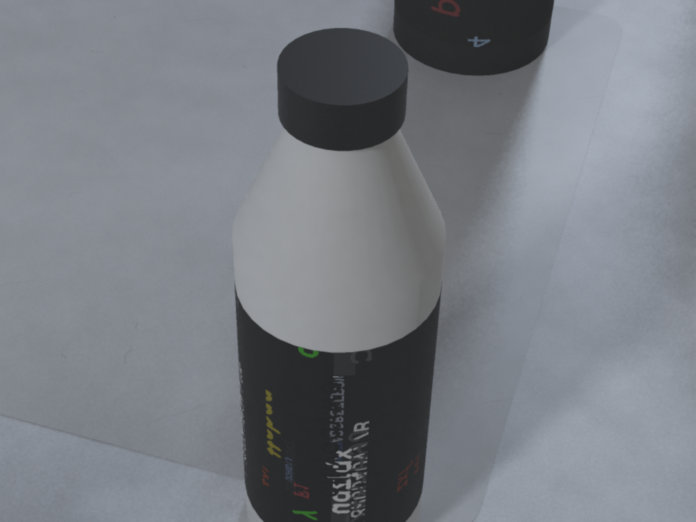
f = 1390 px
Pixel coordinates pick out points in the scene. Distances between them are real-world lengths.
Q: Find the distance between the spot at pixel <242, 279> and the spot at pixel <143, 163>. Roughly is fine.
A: about 21 cm
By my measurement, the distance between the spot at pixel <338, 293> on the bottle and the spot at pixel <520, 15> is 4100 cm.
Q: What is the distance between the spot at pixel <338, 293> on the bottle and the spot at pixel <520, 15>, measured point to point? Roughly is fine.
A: 4100 cm can't be right. It looks like about 28 cm.
